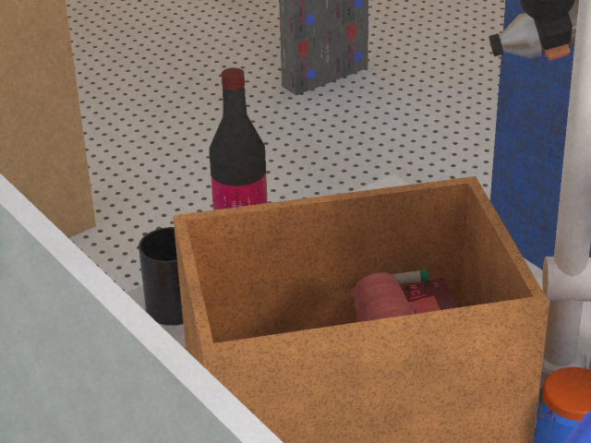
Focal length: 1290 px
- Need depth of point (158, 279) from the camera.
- I'd estimate 1.683m.
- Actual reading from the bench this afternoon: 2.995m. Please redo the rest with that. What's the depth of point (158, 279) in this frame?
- I'll go with the given 2.995m.
